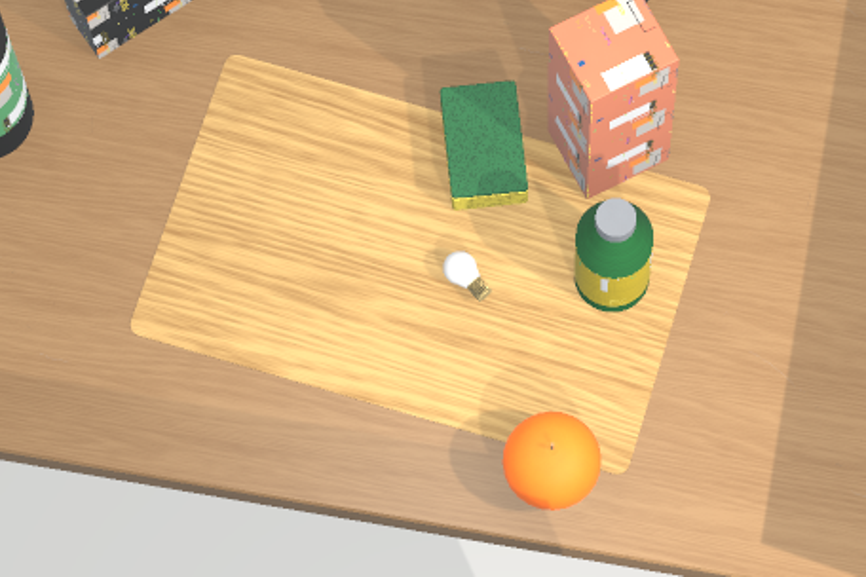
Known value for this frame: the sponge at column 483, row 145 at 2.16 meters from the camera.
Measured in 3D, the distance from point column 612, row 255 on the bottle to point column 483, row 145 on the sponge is 0.13 meters.
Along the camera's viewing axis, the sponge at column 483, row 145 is 2.16 meters out.
